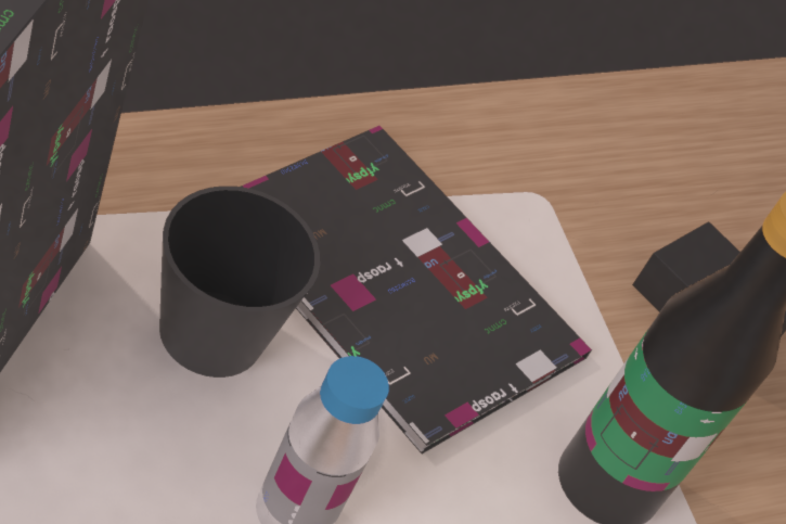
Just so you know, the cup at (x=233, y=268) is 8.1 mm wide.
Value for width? 8.1 mm can't be right. It looks like about 8.1 centimetres.
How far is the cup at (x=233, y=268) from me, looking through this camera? Approximately 93.9 centimetres.
